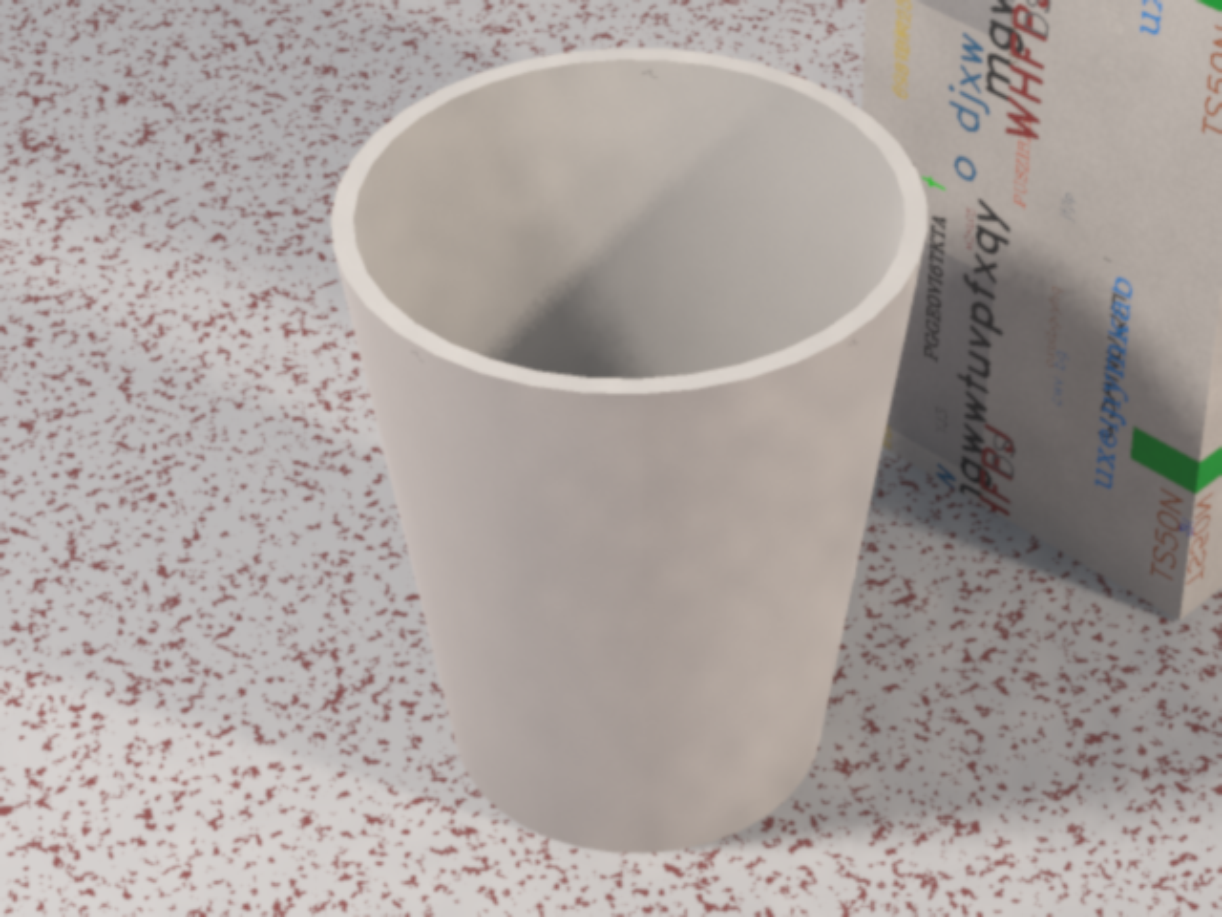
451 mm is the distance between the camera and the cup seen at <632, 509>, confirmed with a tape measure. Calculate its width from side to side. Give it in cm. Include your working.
Distance from the camera = 45.1 cm (as stated)
Opposite edges: (368, 392), (869, 497)
Size in pixels = √((869 − 368)² + (497 − 392)²) = 512 px
Focal length ≈ 3280 px
Physical size = distance from the camera × size in pixels / focal length = 45.1 × 512 / 3280 = 7.0 cm
